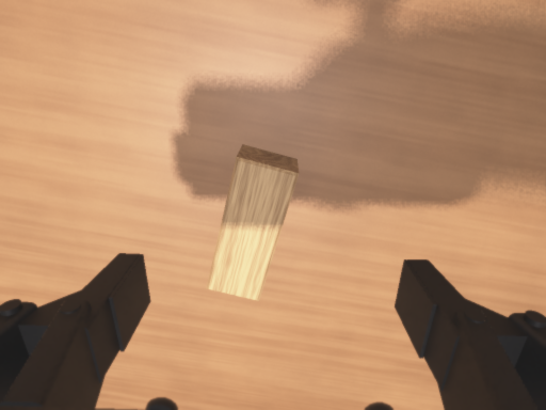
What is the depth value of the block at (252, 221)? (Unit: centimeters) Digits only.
17.5
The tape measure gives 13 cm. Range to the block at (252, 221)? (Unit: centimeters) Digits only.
13
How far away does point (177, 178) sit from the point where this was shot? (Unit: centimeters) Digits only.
14.7
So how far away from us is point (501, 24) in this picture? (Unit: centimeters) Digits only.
12
